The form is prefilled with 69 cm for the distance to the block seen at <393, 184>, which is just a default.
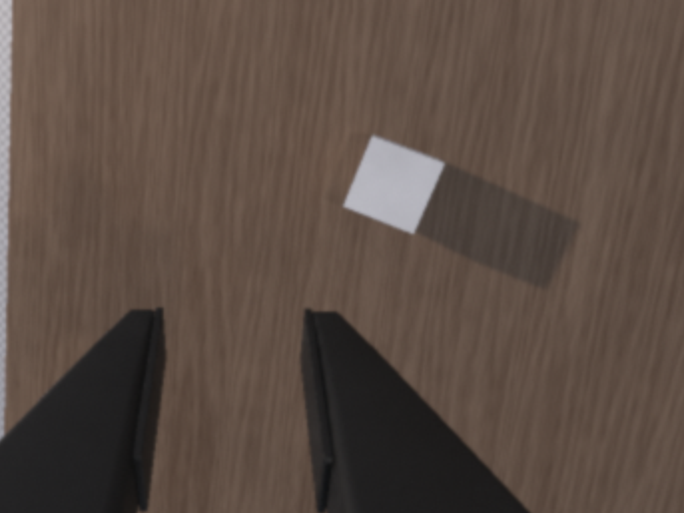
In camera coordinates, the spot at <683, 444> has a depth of 46.4 cm.
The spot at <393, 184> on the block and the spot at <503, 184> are 7.9 cm apart.
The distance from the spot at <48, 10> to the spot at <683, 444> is 49.6 cm.
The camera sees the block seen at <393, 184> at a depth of 40.1 cm.
